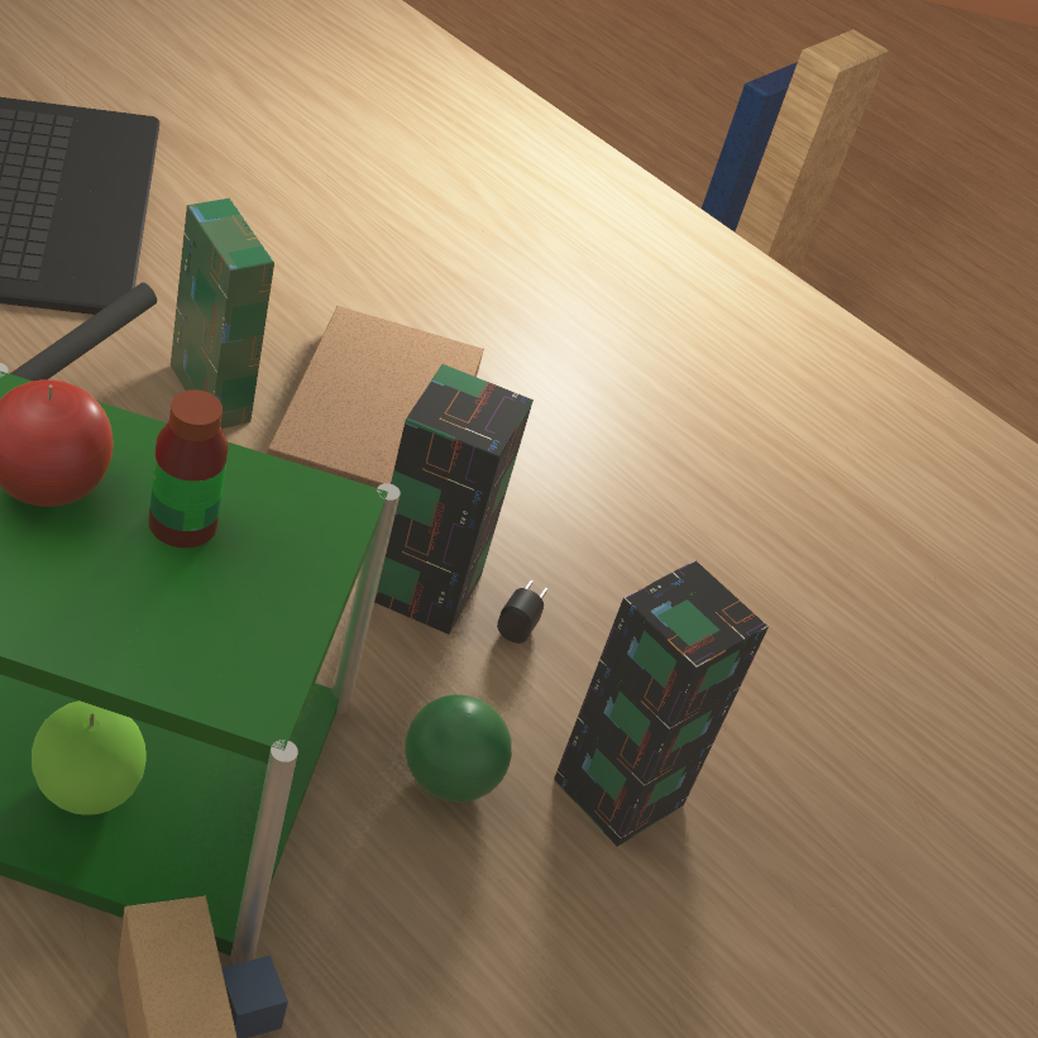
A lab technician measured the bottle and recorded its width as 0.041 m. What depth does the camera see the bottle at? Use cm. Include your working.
Actual size = 4.1 cm (given)
Endpoints: (154, 464), (224, 473)
Apparent size = sqrt((224 - 154)^2 + (473 - 464)^2) = 71 px
Focal length ≈ 1770 px
Distance = focal length * actual size / apparent size = 1770 * 4.1 / 71 = 102.2 cm
